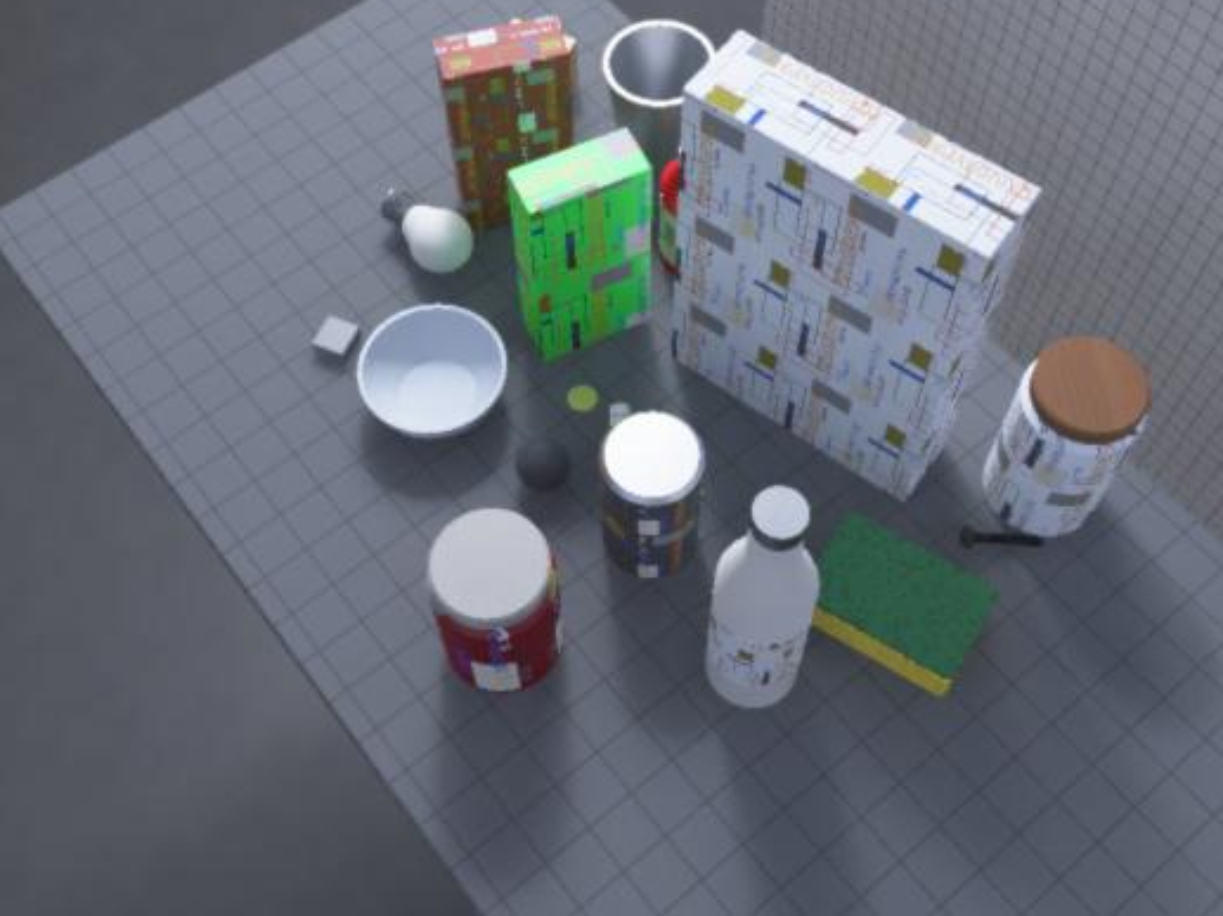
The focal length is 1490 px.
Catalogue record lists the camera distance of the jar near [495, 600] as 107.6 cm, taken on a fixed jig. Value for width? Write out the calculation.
Depth: about 107.6 cm (given)
Edge pixels: (435, 616), (557, 586)
Size in the image = sqrt((557 - 435)^2 + (616 - 586)^2) = 126 px
Real size = depth * size in the image / focal length = 107.6 * 126 / 1490 = 9.1 cm
